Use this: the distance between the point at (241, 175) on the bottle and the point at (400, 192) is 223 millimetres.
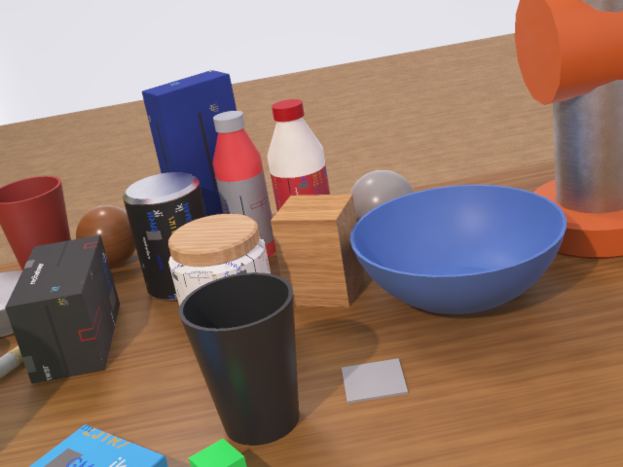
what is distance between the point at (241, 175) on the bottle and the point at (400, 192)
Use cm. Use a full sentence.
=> The straight-line distance between the point at (241, 175) on the bottle and the point at (400, 192) is 22.3cm.
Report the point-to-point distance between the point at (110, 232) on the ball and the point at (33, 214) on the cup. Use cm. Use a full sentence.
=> A straight line from the point at (110, 232) on the ball to the point at (33, 214) on the cup would be 11cm long.
